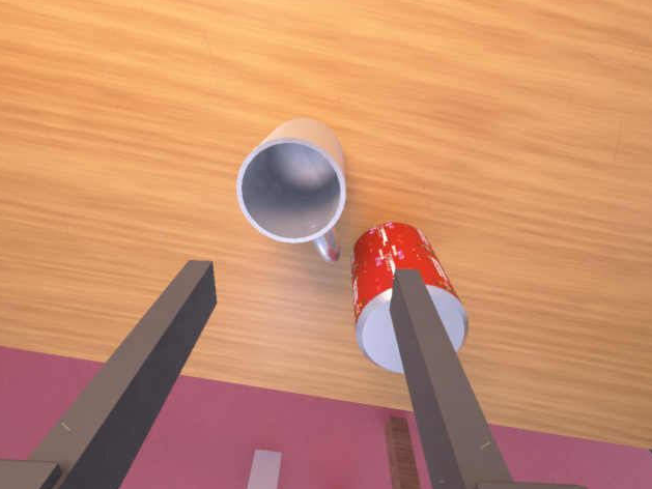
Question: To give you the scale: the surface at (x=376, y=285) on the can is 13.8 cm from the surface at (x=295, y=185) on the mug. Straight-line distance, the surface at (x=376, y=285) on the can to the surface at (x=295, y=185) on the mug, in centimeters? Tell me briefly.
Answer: I'll go with the given 13.8 cm.

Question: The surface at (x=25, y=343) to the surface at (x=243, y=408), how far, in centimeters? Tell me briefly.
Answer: It comes to 155.1 cm.

